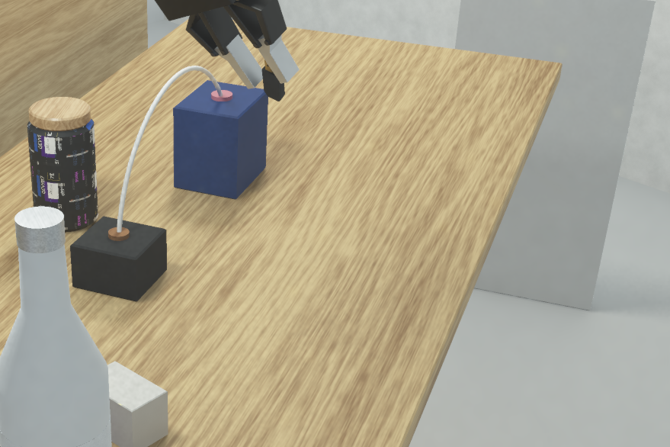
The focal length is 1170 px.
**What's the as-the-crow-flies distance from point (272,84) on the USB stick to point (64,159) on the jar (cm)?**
36.4 cm

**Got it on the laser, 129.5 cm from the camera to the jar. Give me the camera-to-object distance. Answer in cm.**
129.5 cm

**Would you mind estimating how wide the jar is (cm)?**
7.2 cm

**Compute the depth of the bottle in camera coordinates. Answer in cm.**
75.7 cm

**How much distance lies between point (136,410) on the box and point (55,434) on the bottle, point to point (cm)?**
22.4 cm

